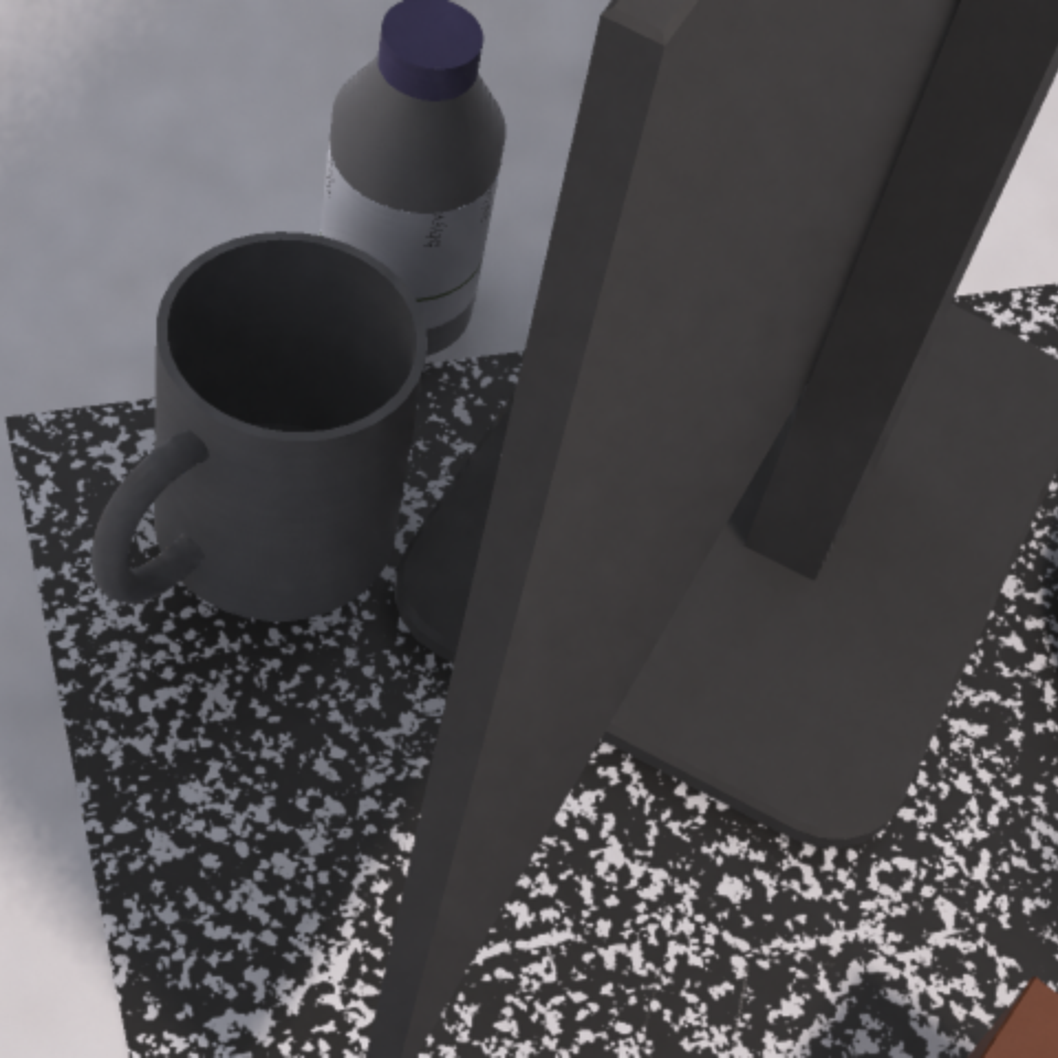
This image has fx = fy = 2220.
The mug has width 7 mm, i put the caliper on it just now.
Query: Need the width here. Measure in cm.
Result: 7 mm can't be right. It looks like about 7 centimeters.
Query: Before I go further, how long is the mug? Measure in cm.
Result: 11.5 centimeters
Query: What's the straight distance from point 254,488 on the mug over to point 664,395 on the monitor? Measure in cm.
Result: 26.3 centimeters
